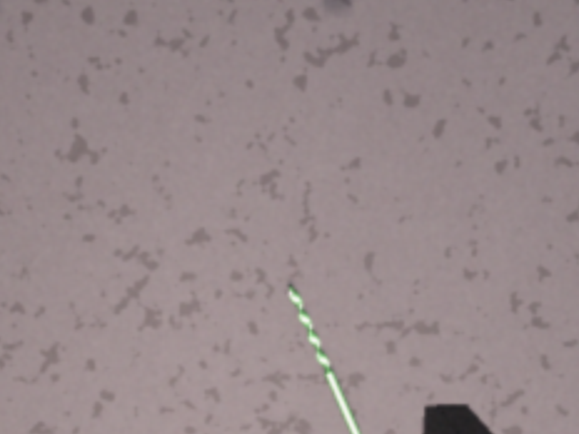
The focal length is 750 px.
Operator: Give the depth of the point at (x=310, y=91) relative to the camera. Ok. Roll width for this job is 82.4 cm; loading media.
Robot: roughly 23.7 cm
